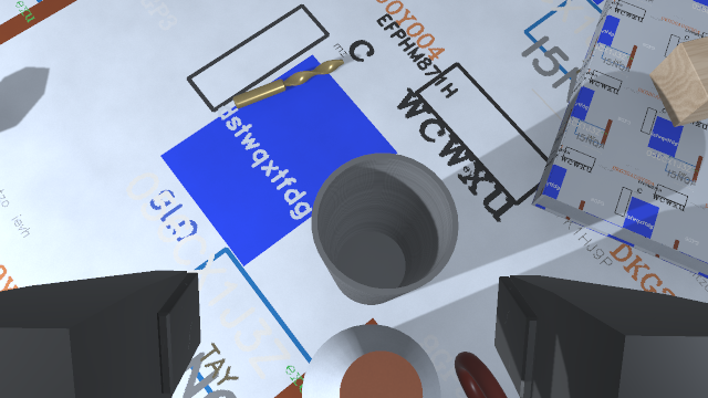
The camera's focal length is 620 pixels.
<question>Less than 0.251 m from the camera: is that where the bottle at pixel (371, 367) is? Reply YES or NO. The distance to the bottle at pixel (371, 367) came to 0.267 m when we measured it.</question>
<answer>NO</answer>
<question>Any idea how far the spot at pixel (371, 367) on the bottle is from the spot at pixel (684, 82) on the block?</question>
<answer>0.362 m</answer>
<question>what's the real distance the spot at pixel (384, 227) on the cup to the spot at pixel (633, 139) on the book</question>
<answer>0.213 m</answer>
